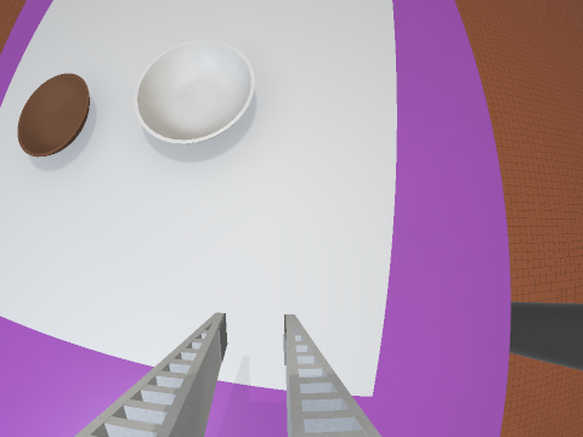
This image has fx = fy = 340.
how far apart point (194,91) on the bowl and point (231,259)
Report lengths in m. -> about 0.147 meters
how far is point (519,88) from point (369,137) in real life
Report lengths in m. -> about 1.227 meters
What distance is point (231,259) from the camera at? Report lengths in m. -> about 0.252 meters
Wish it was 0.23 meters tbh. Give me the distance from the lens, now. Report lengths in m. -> about 0.252 meters
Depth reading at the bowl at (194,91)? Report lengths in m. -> about 0.273 meters
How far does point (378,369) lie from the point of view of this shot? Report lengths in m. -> about 0.24 meters
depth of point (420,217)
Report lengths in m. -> about 0.263 meters
